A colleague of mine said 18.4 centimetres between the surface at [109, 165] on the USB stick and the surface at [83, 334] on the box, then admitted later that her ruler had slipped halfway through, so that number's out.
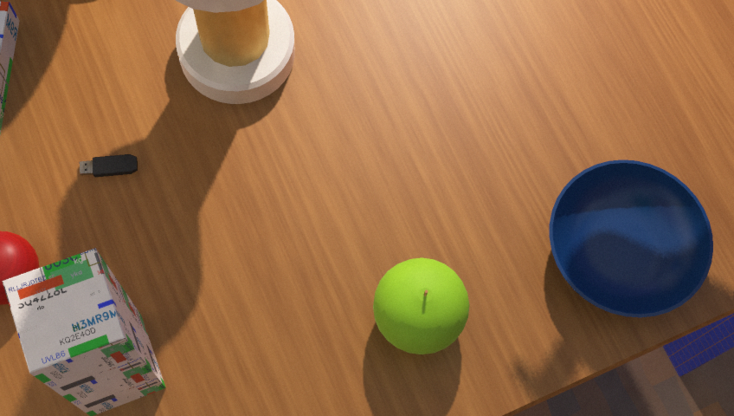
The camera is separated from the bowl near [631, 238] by 95.1 centimetres.
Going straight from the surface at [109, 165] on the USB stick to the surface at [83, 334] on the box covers 27.5 centimetres.
